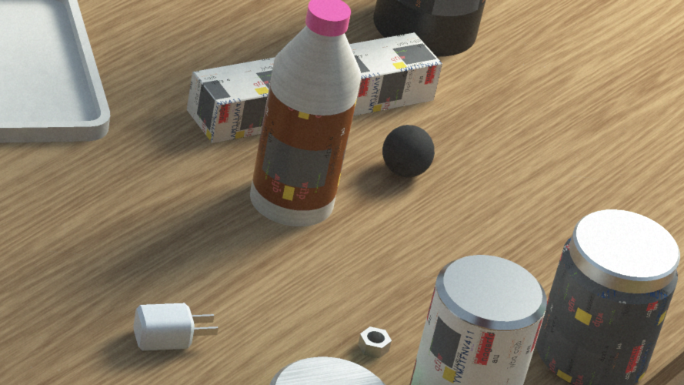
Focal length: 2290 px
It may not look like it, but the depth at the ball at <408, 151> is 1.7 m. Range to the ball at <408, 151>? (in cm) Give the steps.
Depth ≈ 170.0 cm (your figure)
No estimate is needed, so the answer is 170.0 cm.
